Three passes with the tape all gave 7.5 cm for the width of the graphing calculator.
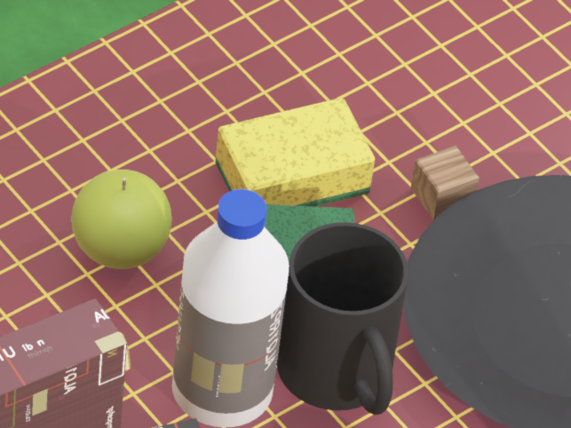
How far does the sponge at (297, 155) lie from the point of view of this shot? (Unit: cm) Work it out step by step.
Physical size ≈ 6.7 cm
Edges: (283, 112), (305, 205)
Size in pixels = √((305 - 283)² + (205 - 112)²) = 96 px
Focal length ≈ 3670 px
Distance from the camera = focal length · physical size / size in pixels = 3670 · 6.7 / 96 = 256.1 cm
